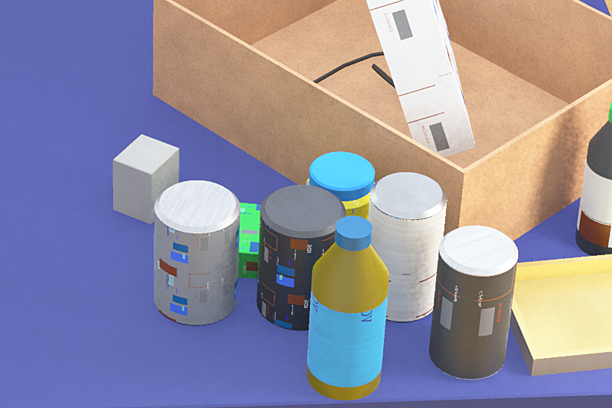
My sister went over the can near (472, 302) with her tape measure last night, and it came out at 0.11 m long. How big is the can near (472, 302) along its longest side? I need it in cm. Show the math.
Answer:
True size = 11.0 cm, as given
There's nothing to calculate: the length is 11.0 cm.
